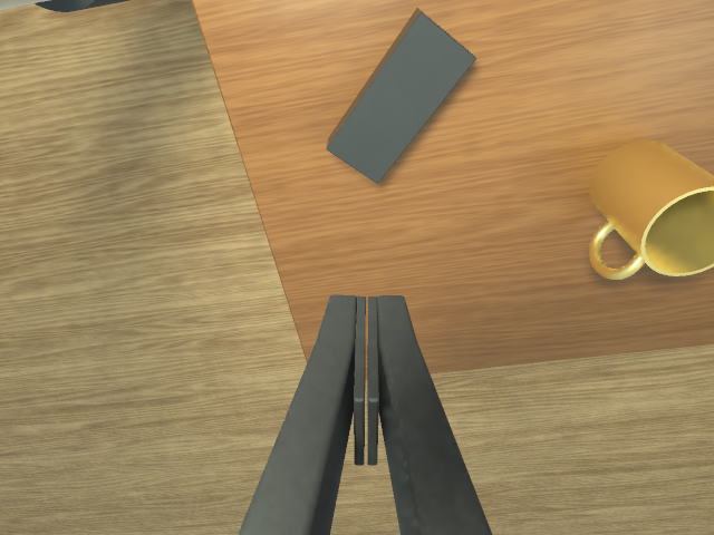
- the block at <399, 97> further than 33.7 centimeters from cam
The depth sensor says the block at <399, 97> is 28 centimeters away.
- nope
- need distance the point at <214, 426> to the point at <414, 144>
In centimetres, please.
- 112.3 centimeters
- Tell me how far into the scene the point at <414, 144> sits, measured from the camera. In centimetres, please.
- 32.1 centimeters
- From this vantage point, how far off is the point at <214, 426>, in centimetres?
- 123.8 centimeters
